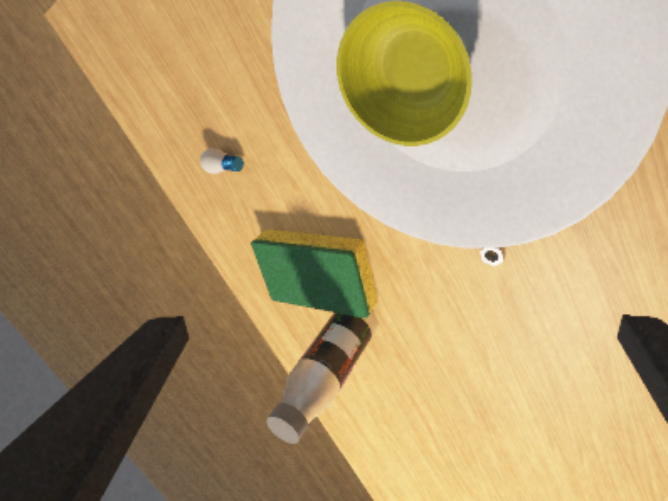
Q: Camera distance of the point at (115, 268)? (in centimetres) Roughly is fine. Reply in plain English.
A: The camera is 267 cm from the point at (115, 268).
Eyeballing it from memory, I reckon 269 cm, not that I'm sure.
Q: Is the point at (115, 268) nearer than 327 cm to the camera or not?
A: Yes.
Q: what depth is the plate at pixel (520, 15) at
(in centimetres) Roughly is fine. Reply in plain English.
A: Estimated at 24 cm.
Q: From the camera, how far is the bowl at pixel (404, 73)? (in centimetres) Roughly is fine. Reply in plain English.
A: Roughly 29 cm.
